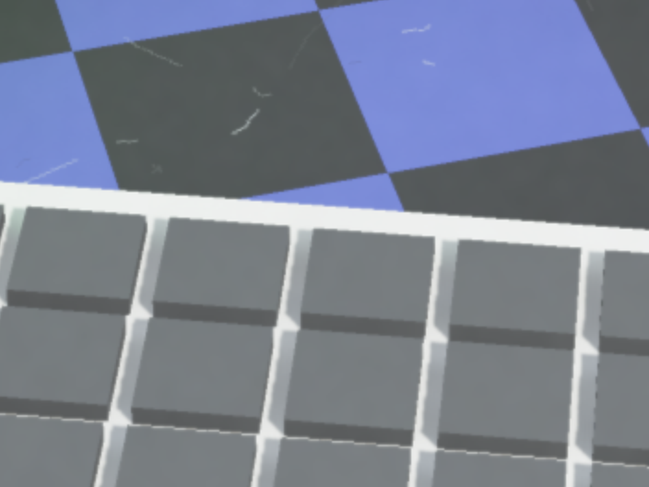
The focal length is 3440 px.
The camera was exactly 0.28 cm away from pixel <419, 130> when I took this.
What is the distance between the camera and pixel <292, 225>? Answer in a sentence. Pixel <292, 225> sits about 45.5 cm away.
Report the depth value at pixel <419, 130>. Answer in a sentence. It looks closer to 49 cm, so I'd double-check that 0.28 cm.
